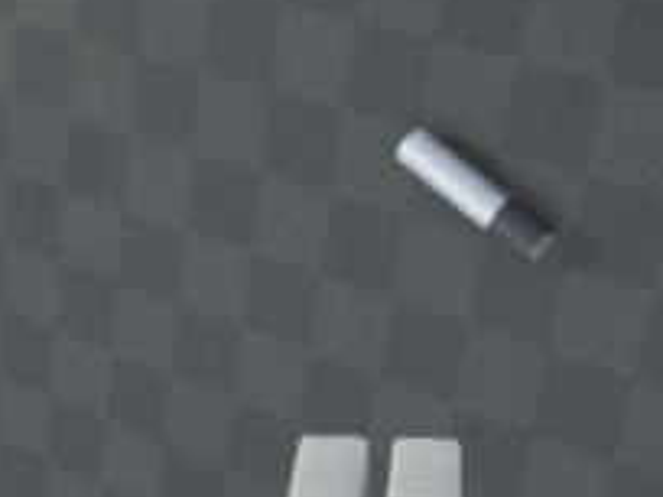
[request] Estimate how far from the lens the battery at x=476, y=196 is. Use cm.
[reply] Approx. 28 centimetres
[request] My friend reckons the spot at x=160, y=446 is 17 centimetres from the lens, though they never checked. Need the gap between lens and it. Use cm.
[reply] Approx. 36 centimetres
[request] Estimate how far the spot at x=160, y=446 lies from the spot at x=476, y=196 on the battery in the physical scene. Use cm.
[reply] Approx. 14 centimetres
